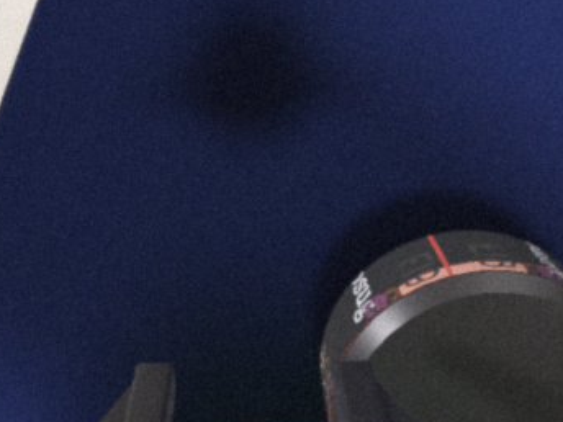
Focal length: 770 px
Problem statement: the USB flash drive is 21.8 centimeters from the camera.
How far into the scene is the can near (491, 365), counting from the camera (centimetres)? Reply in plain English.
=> The camera is separated from the can near (491, 365) by 21 cm.
